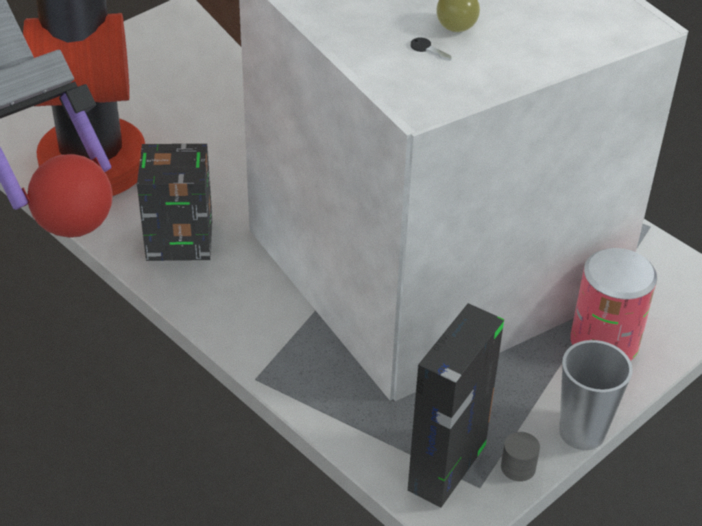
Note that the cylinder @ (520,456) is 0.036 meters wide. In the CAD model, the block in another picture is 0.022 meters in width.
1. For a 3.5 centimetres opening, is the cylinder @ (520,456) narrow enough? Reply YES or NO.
NO
